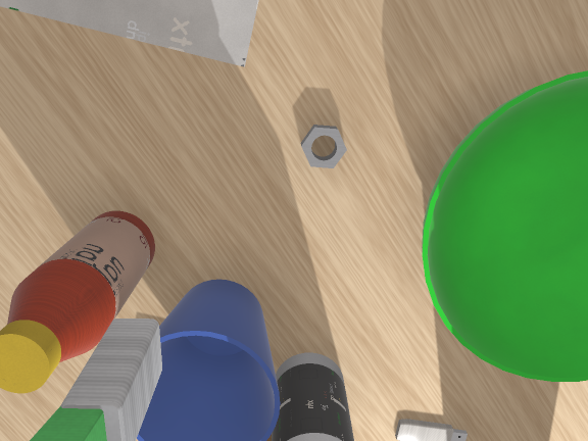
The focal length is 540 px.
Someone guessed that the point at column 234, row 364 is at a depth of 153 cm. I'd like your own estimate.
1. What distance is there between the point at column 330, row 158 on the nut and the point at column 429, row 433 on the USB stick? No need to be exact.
roughly 23 cm
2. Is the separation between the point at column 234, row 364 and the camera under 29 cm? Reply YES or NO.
NO
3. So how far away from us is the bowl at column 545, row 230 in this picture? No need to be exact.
roughly 38 cm
